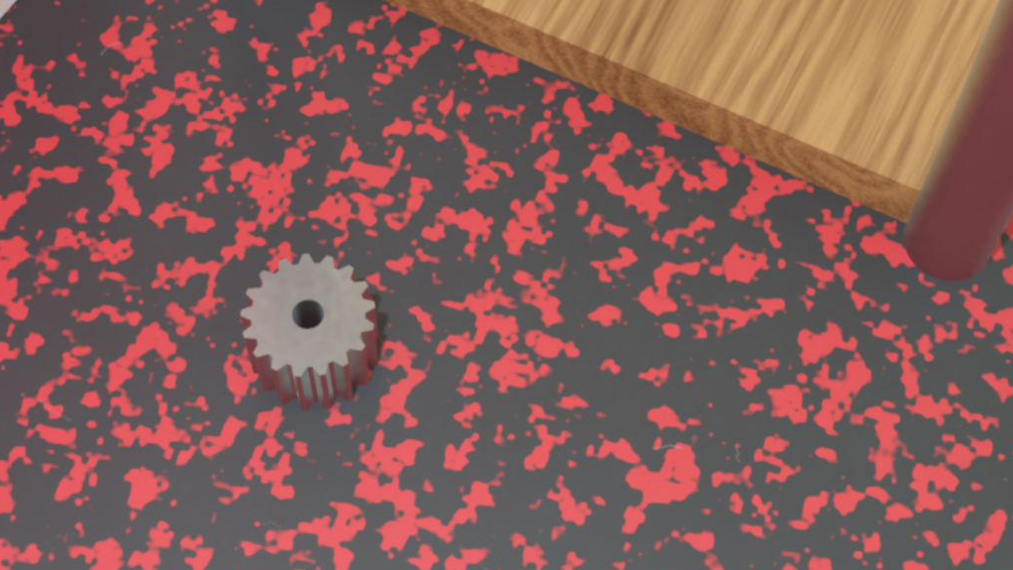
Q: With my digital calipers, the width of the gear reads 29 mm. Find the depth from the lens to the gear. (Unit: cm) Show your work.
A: True size = 2.9 cm (given)
Edges: (244, 340), (376, 324)
Apparent size = √((376 - 244)² + (340 - 324)²) = 133 px
Focal length ≈ 2030 px
Distance from the camera = focal length · true size / apparent size = 2030 · 2.9 / 133 = 44.3 cm
